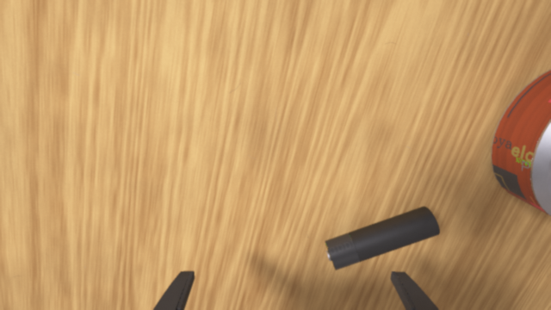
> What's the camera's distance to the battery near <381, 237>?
6.6 inches
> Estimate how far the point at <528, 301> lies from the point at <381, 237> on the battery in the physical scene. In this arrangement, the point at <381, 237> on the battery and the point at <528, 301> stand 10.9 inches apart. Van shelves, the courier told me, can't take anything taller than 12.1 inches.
10.9 inches
